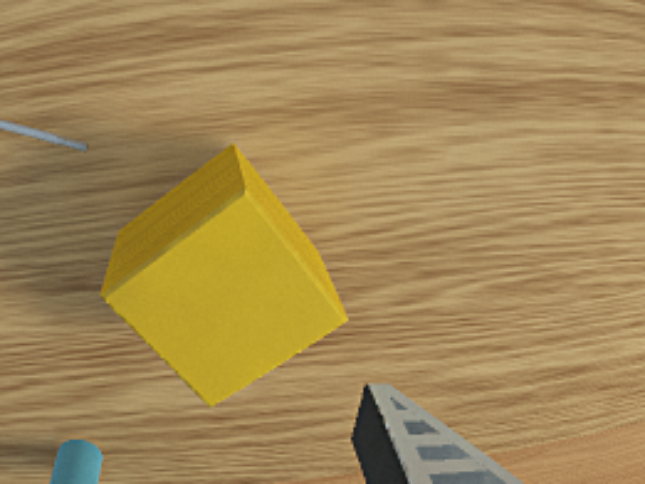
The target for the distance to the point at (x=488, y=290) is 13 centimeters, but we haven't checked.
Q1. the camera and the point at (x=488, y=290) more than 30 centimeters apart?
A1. No.

